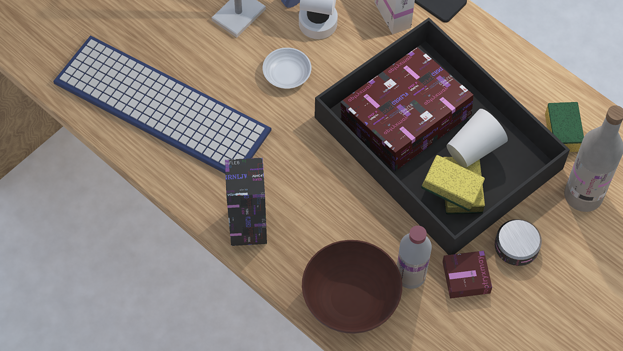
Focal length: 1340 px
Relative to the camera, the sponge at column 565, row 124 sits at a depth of 2.63 m.
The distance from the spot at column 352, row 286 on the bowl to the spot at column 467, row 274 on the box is 0.21 m.
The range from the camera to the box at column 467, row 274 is 2.48 m.
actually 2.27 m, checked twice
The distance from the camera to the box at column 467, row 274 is 2.27 m.
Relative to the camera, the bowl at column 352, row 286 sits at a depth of 2.28 m.
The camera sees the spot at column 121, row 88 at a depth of 2.46 m.
